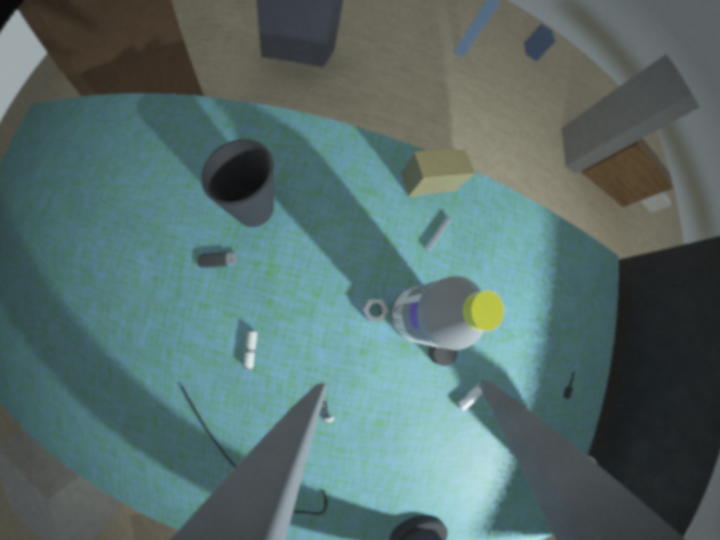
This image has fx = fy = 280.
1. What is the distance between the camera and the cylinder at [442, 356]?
I'd estimate 32.2 centimetres.
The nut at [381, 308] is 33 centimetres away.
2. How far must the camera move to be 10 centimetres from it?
Going by the figure you gave, it's 23 centimetres.
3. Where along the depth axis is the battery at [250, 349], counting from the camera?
Depth: 29.6 centimetres.
